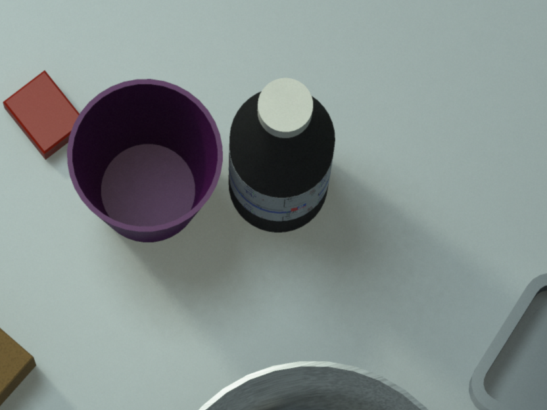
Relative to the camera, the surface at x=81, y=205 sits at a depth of 2.3 m.
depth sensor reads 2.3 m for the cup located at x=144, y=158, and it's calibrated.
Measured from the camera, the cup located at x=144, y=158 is 2.3 m away.
